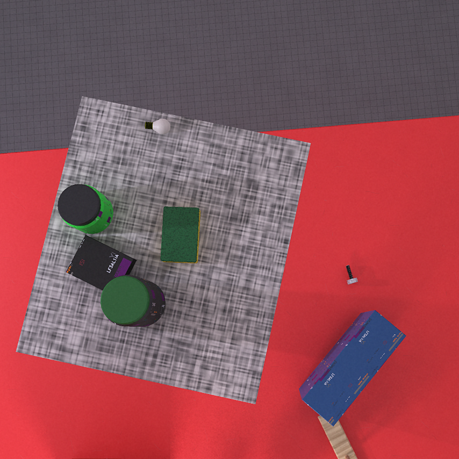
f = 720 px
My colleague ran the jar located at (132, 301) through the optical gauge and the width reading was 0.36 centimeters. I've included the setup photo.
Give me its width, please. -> About 7.9 centimeters, going by the photo. Is 0.36 centimeters a typo?
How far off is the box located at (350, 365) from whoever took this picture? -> approximately 105.5 centimeters
